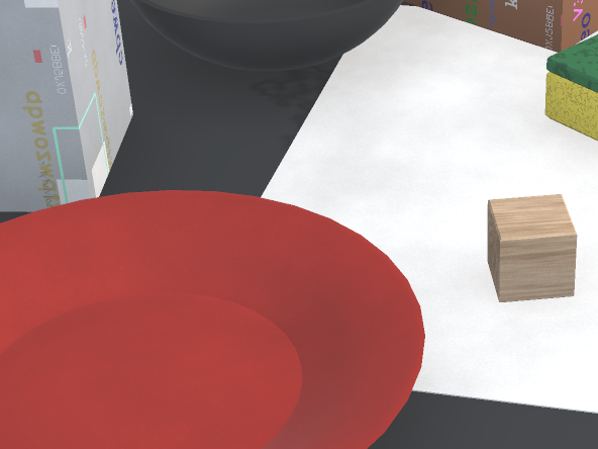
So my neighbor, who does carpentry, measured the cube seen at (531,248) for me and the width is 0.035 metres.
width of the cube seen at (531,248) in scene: 0.035 metres
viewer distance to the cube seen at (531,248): 0.57 metres
